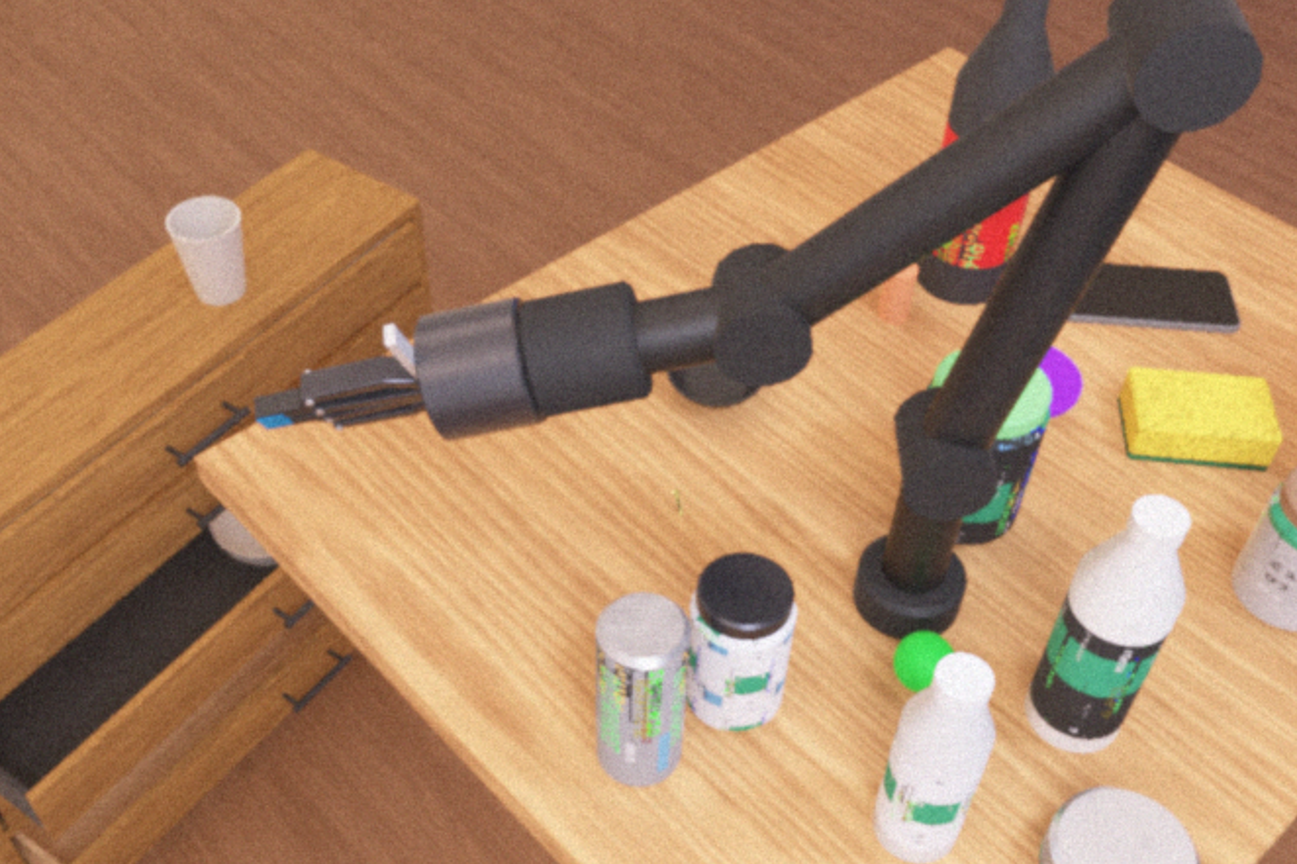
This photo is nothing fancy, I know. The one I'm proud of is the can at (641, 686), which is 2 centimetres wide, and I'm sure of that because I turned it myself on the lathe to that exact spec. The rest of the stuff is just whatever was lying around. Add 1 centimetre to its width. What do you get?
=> 3 centimetres
